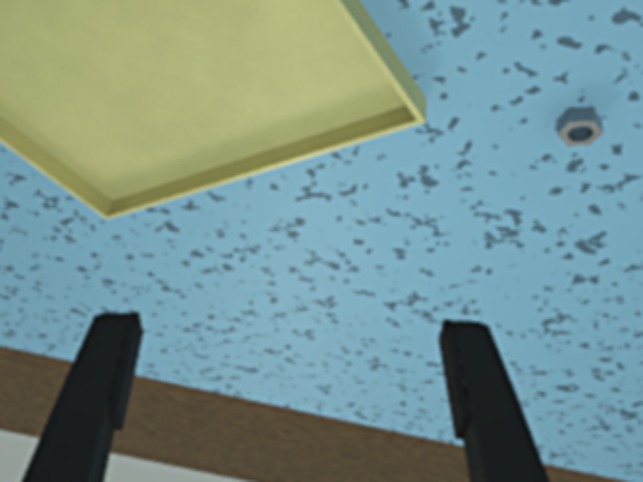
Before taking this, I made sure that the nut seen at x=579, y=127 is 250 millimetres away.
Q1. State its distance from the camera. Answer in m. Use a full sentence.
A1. The scene depth at the nut seen at x=579, y=127 is 0.25 metres.

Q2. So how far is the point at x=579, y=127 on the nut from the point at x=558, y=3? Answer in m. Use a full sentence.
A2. The segment joining the point at x=579, y=127 on the nut and the point at x=558, y=3 has a length of 0.058 metres.

